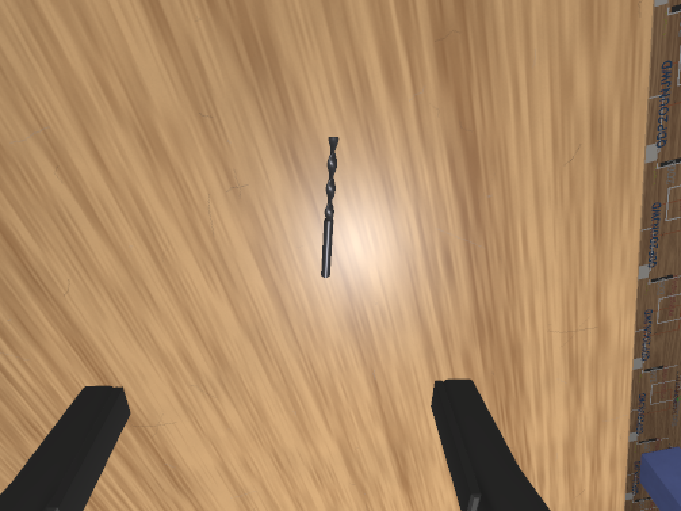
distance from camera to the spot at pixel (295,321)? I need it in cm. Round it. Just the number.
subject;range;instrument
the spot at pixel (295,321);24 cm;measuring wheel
24
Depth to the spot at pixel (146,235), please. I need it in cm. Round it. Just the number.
21
